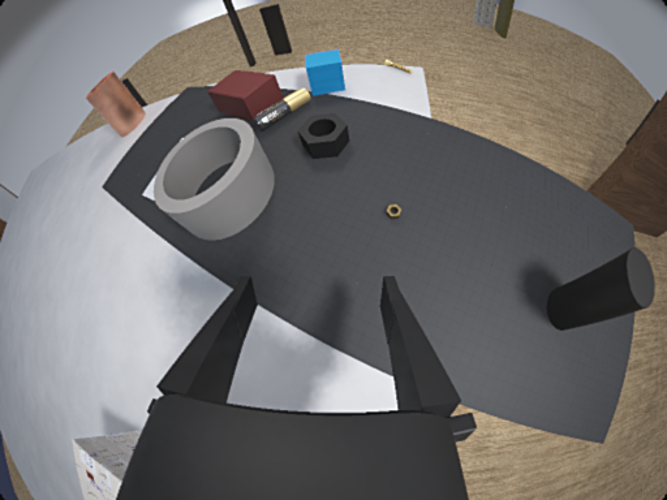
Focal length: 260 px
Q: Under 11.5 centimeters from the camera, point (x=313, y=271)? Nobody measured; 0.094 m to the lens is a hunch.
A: No.
